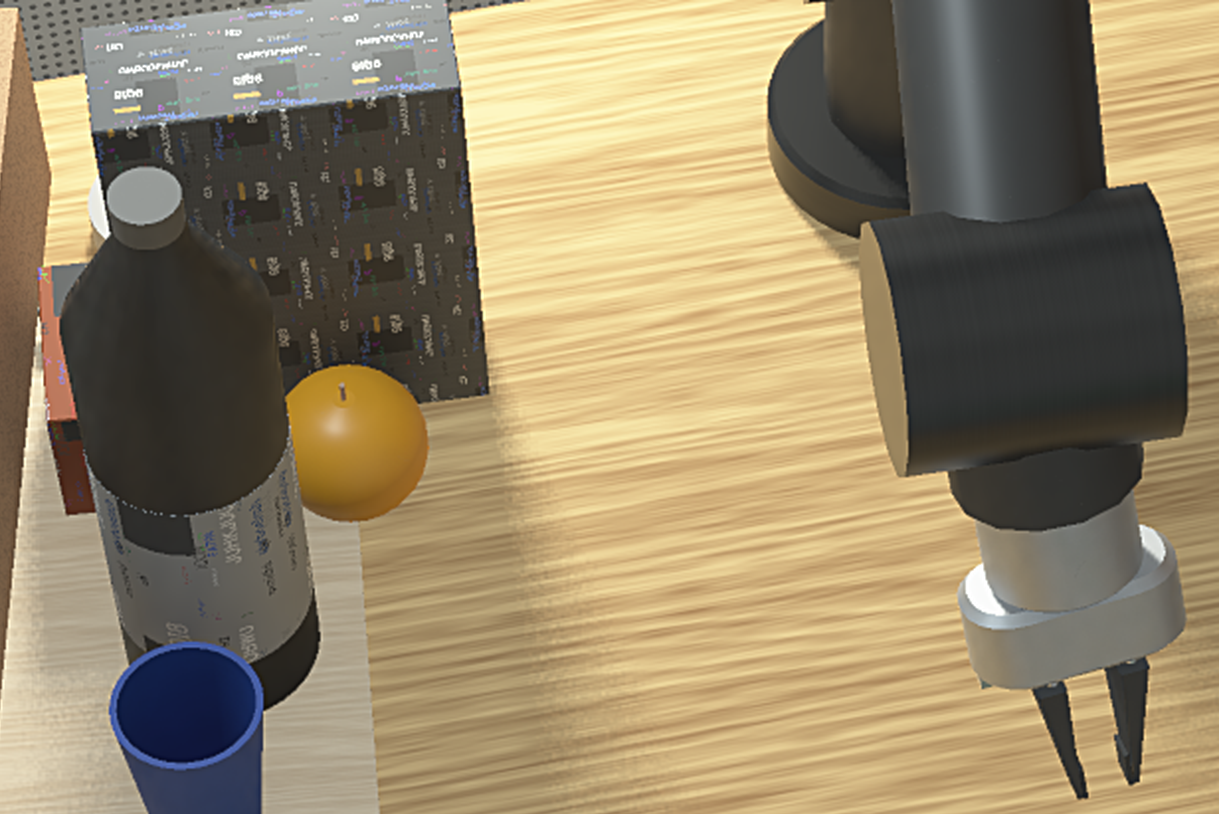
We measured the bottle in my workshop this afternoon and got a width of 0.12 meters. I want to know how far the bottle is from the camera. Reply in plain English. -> The distance from the camera to the bottle is 2.79 meters.
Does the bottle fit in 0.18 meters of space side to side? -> Yes.
